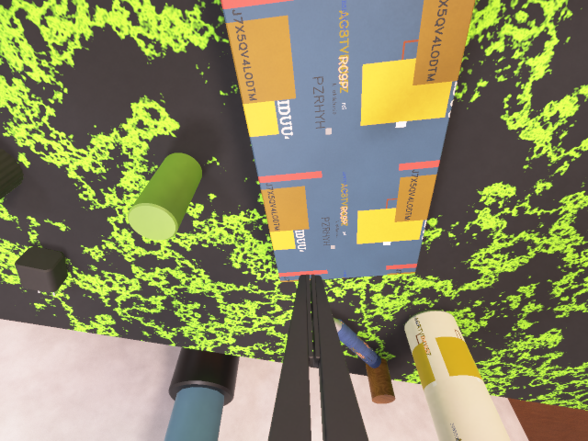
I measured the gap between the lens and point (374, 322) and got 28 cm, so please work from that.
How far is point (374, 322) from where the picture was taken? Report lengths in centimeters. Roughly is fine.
28 cm.
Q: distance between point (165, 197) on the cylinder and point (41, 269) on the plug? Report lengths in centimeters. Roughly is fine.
About 14 cm.
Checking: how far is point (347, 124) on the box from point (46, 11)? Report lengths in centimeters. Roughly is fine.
About 14 cm.
